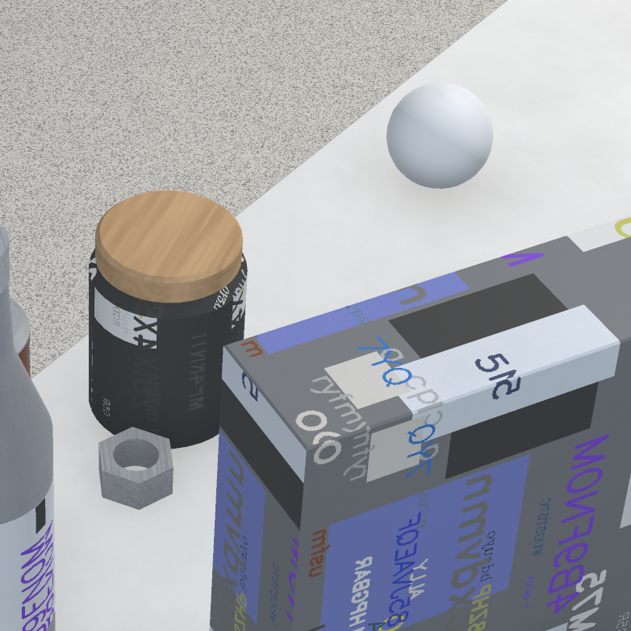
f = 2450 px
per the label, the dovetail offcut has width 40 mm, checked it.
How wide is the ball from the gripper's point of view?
54 mm
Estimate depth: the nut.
1092 mm
